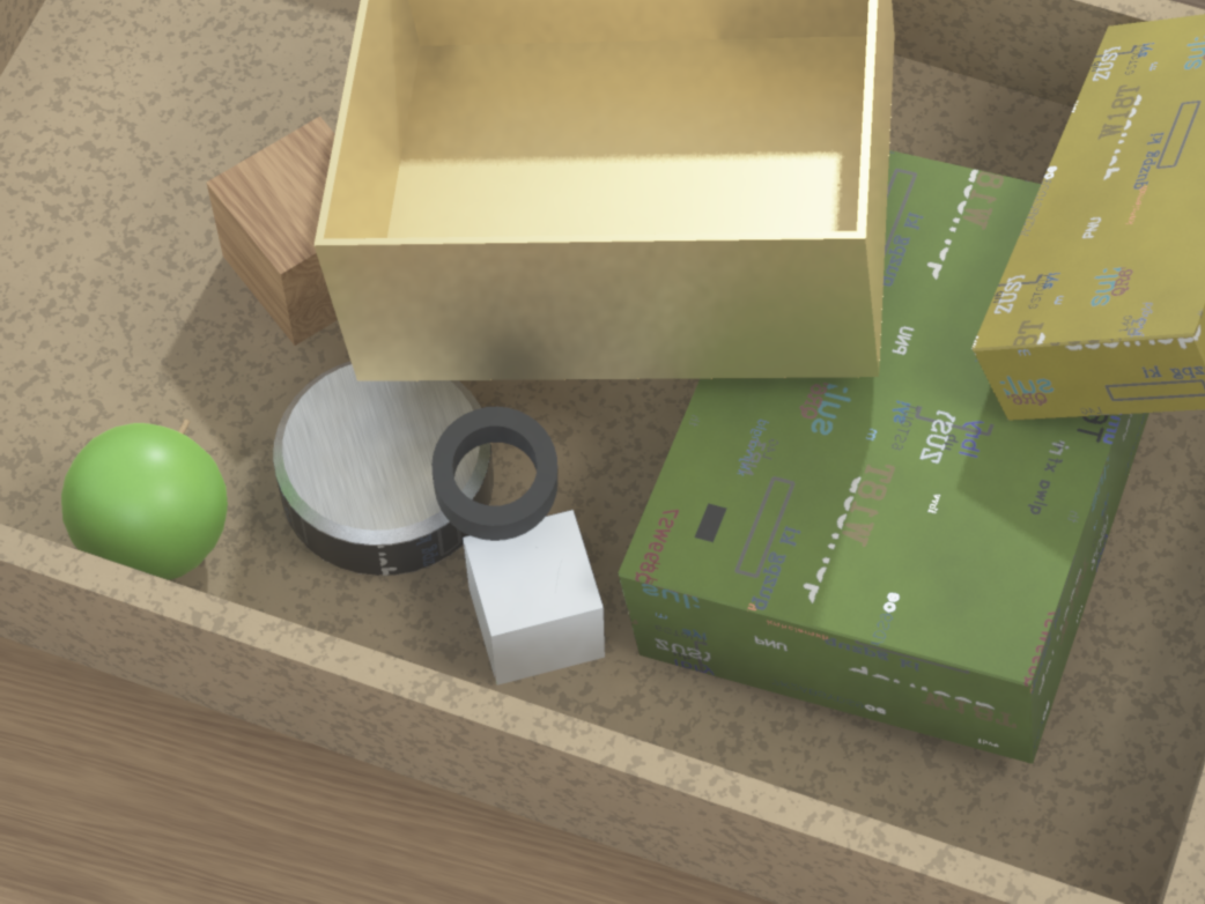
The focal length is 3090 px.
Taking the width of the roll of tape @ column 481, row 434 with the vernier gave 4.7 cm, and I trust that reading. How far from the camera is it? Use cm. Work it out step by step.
Physical size ≈ 4.7 cm, as given
Edges: (433, 473), (556, 473)
Size in the image = 556 - 433 = 123 px
Distance from the camera = focal length * physical size / size in the image = 3090 * 4.7 / 123 = 118.1 cm
